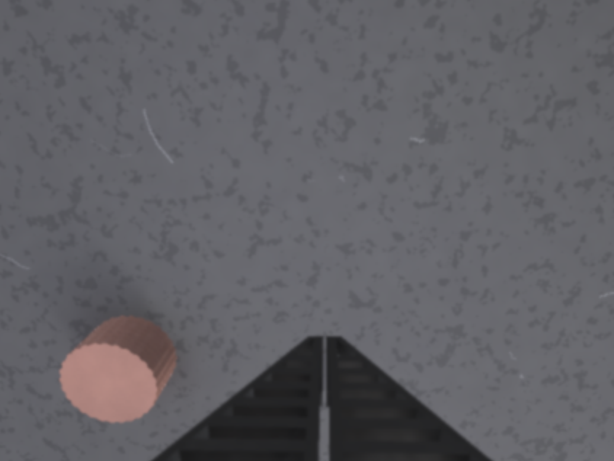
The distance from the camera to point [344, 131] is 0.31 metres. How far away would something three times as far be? 0.93 metres
